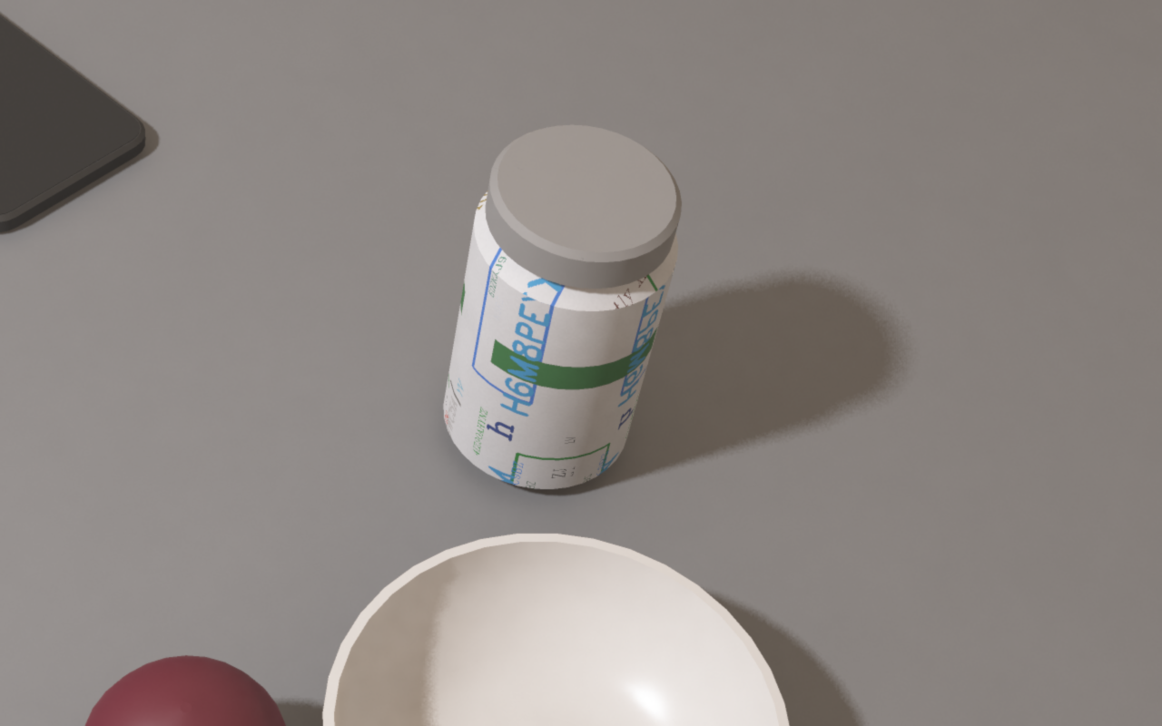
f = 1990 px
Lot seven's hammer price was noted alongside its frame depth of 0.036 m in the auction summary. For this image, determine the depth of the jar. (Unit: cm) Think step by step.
Actual size ≈ 6.0 cm
Edge pixels: (462, 290), (658, 323)
Size in the image = sqrt((658 - 462)^2 + (323 - 290)^2) = 199 px
Distance = focal length * actual size / size in the image = 1990 * 6.0 / 199 = 60.0 cm
